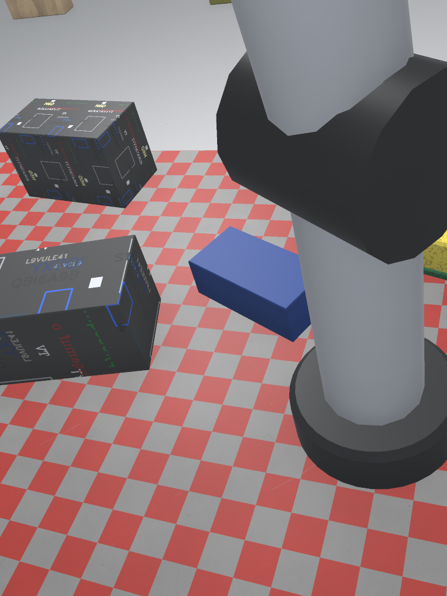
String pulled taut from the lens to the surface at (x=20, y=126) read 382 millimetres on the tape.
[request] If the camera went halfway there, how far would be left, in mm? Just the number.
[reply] 191
